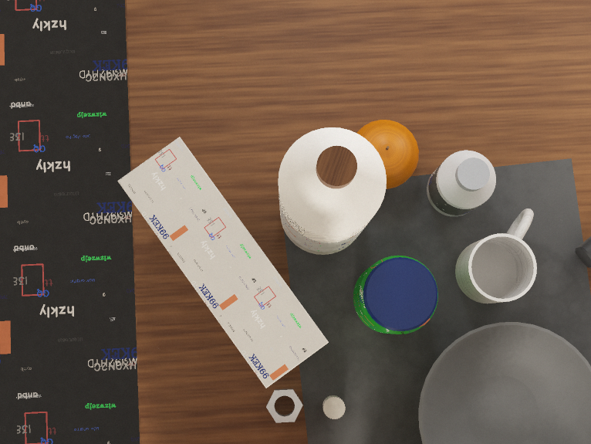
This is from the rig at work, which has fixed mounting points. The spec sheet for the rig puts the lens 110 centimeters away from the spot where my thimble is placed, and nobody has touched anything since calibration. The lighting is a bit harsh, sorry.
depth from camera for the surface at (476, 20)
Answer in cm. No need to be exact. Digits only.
109
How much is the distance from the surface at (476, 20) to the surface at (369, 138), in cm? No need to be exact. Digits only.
19
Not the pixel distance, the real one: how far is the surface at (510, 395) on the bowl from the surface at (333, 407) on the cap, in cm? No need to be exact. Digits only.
18
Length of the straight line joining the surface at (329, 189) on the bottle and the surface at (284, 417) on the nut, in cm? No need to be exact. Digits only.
34
